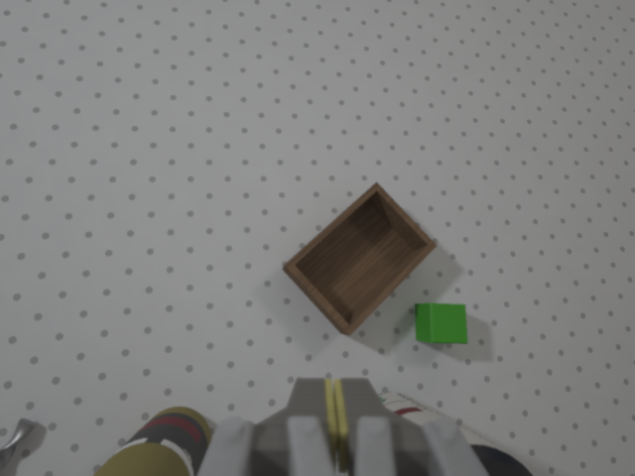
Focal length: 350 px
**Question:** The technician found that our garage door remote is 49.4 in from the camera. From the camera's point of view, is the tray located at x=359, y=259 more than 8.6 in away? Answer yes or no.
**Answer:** yes

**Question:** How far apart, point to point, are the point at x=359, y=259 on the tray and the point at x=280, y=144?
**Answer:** 4.4 in

